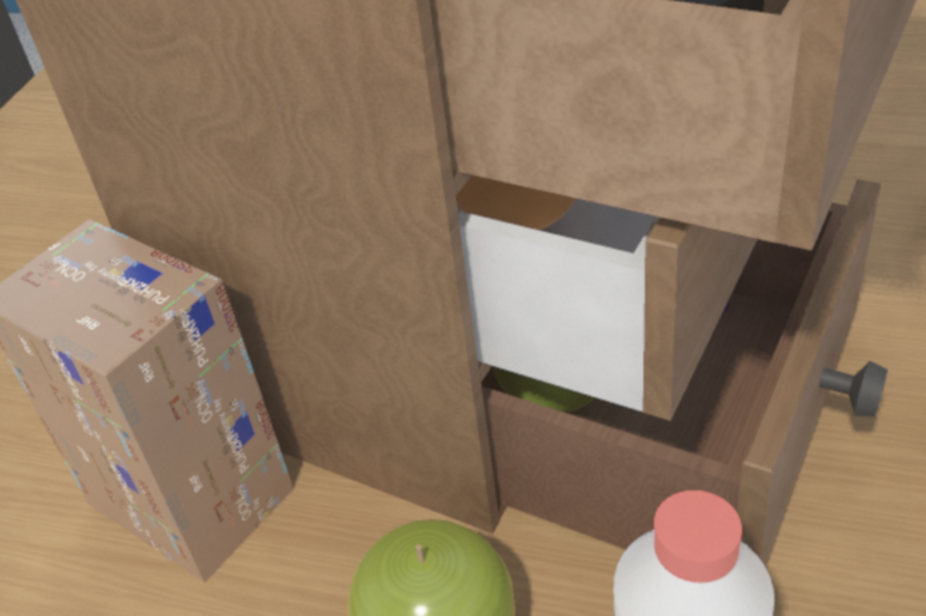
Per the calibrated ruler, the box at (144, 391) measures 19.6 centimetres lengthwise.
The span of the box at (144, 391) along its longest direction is 19.6 centimetres.
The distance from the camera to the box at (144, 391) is 49.3 centimetres.
